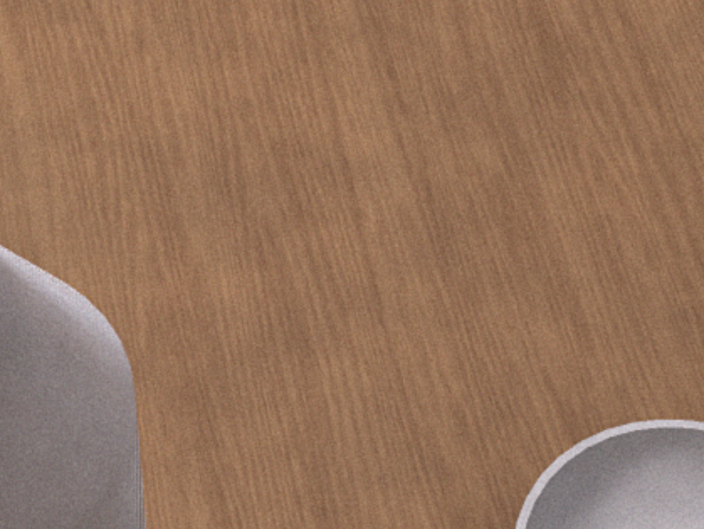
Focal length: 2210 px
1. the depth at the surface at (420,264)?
32.9 inches
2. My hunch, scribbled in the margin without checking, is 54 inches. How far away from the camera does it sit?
32.9 inches
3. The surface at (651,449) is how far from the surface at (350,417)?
4.2 inches
